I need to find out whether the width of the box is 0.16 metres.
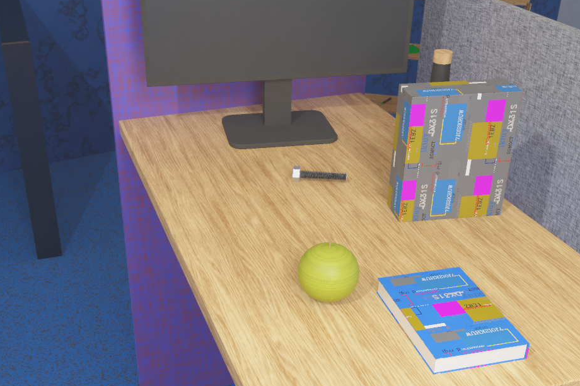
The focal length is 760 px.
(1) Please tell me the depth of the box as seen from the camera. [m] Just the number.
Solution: 1.165
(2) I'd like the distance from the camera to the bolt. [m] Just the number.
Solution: 1.342
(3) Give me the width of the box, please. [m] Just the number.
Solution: 0.184
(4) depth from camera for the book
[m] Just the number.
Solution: 0.948
